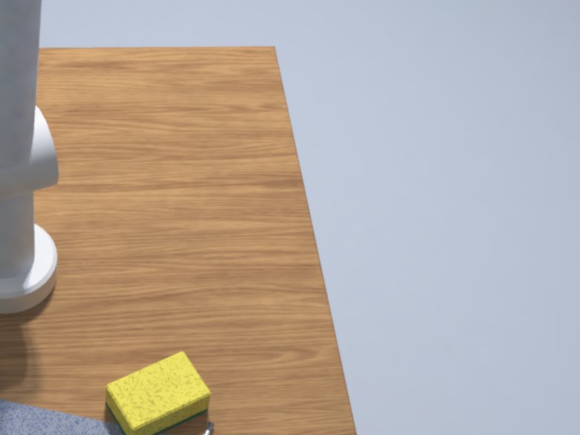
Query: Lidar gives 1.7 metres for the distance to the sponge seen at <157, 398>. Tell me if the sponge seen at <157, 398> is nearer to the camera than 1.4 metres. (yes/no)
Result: No.
